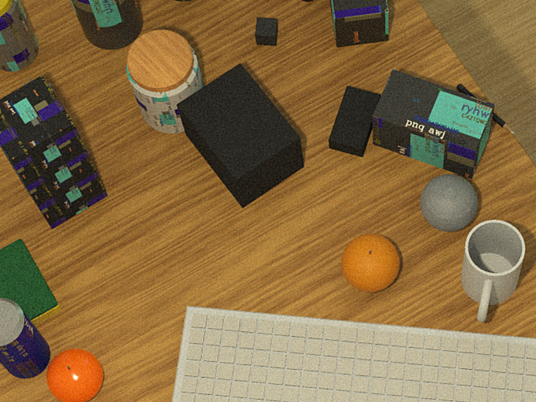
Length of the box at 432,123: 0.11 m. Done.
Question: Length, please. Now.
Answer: 0.11 m

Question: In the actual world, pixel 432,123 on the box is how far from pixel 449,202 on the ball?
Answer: 0.08 m

